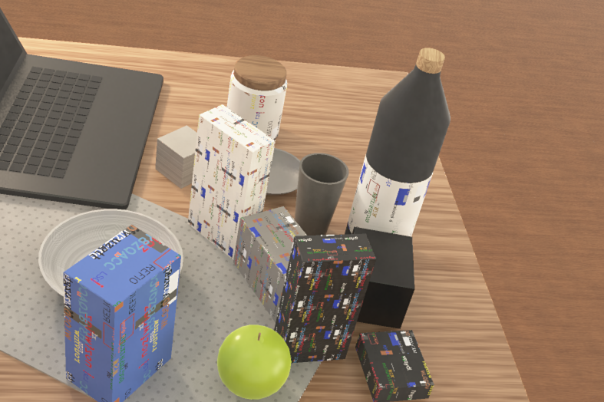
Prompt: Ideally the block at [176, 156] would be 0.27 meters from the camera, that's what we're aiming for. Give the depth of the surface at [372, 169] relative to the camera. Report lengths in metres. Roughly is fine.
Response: Roughly 1.03 meters

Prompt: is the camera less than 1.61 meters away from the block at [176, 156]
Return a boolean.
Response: True

